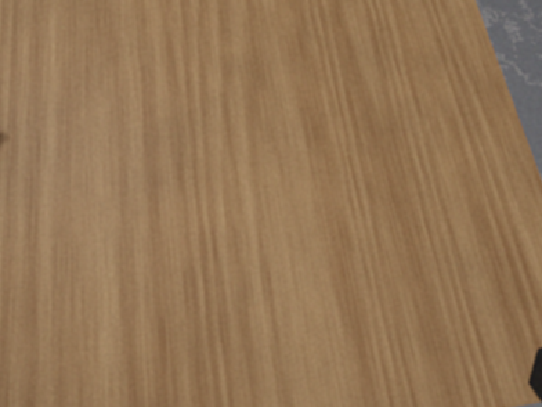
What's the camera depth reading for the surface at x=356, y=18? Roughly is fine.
Roughly 0.37 metres from the viewpoint.

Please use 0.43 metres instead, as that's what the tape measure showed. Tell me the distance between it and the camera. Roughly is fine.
That's 0.43 metres.

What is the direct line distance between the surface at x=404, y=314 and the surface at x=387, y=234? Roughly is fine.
Straight line: 0.06 metres.

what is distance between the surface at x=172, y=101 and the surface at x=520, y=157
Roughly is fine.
I get 0.3 metres.

